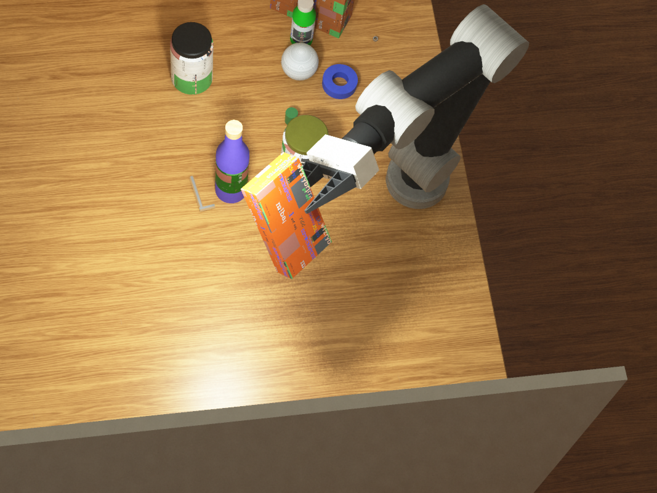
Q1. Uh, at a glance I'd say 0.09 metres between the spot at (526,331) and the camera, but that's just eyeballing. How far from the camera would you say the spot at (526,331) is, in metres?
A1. 3.3 metres.

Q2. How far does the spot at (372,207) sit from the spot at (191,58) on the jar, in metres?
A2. 0.44 metres.

